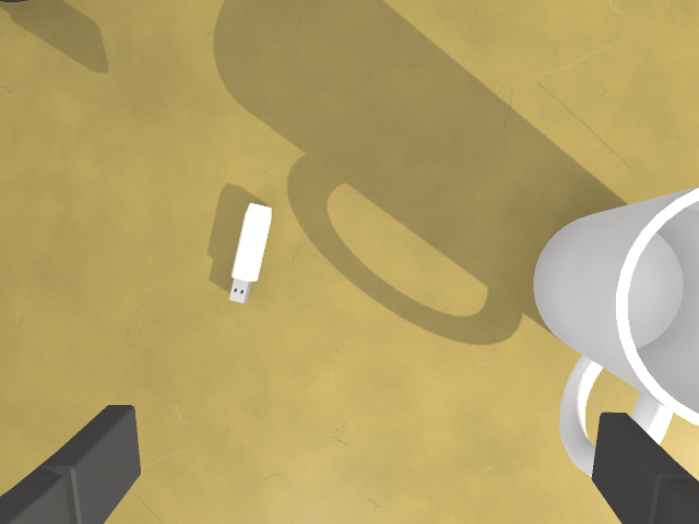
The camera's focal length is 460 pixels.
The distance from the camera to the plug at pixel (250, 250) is 23.7 cm.
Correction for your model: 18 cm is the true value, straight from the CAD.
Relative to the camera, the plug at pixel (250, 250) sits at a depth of 18 cm.
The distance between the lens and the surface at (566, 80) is 16.8 cm.
